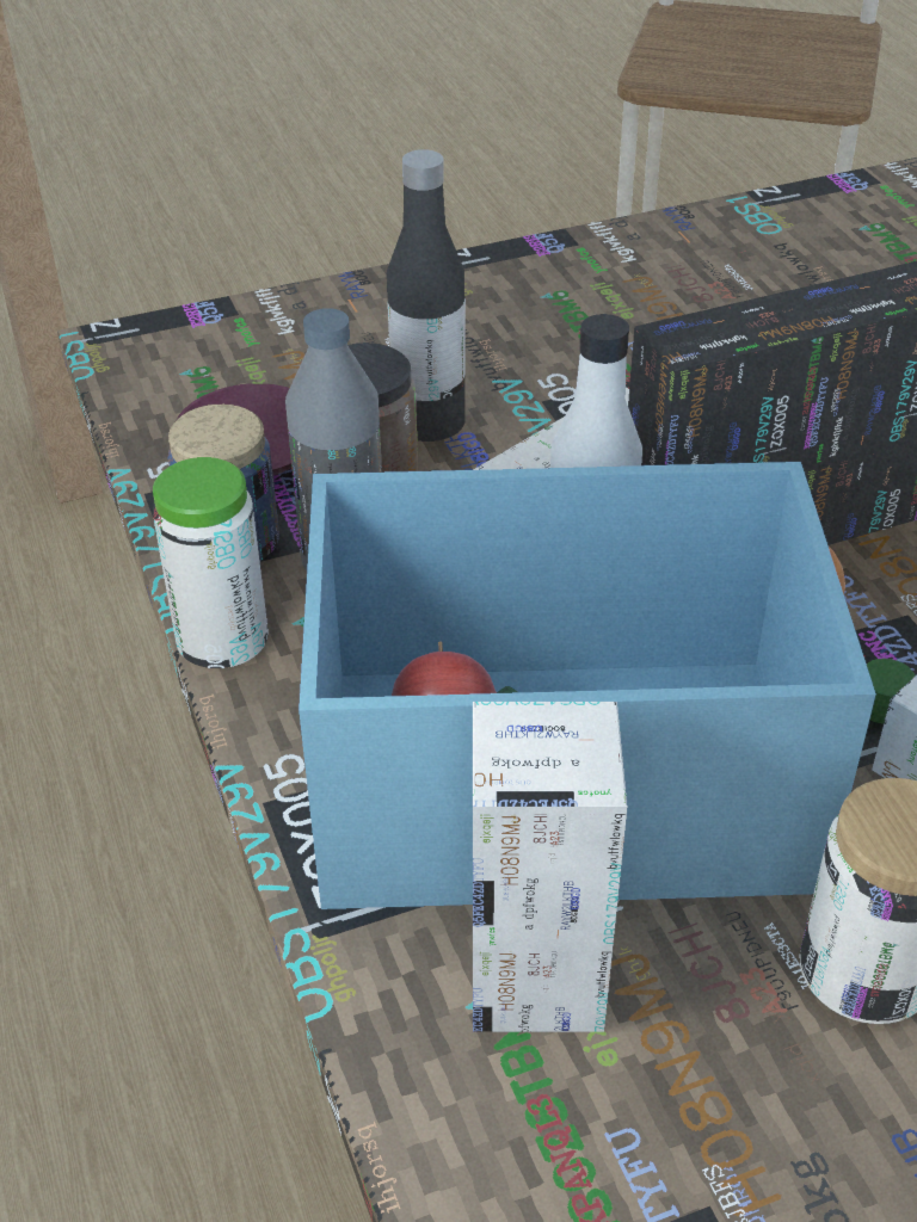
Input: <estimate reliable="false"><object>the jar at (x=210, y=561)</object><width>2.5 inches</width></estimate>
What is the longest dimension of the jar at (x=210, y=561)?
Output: 5.8 inches
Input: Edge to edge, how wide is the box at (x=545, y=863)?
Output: 2.8 inches
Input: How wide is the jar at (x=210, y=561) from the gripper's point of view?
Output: 2.4 inches
